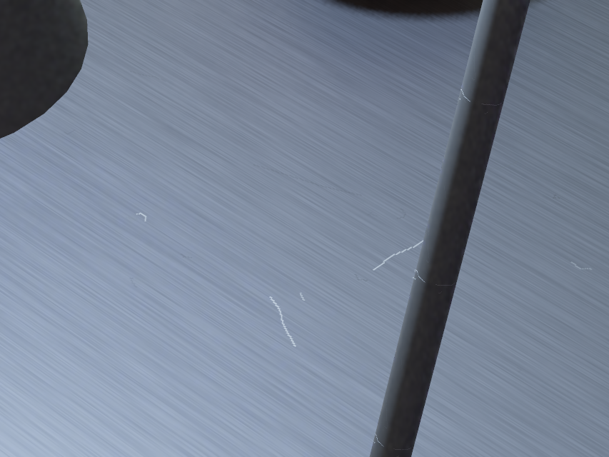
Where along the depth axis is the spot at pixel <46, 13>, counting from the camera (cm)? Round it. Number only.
66
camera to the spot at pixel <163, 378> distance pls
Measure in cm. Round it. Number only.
96
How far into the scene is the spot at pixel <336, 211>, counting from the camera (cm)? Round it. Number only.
103
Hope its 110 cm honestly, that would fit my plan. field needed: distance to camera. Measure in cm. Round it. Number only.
103
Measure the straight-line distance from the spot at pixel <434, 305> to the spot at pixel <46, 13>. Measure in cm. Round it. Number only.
16
